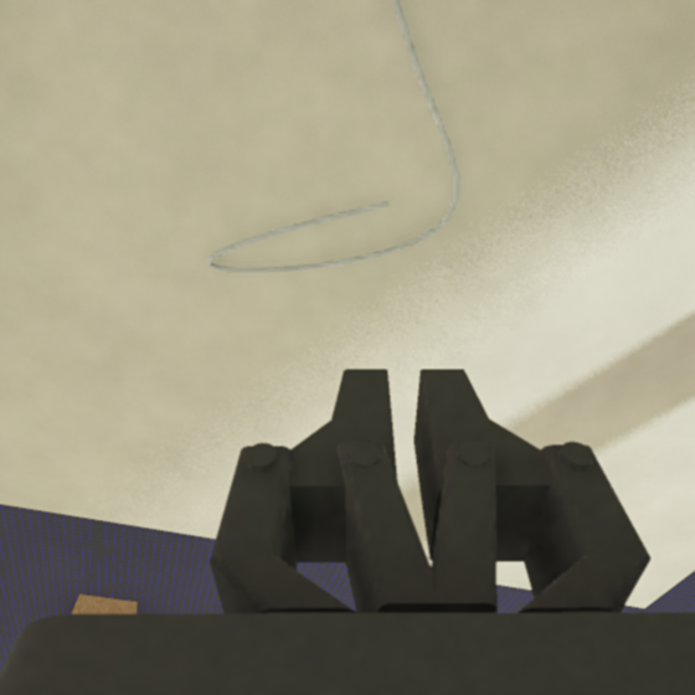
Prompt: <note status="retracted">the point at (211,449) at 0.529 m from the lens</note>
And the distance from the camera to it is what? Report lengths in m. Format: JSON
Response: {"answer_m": 0.423}

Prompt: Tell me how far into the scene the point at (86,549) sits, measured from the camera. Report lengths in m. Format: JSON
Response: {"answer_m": 2.064}

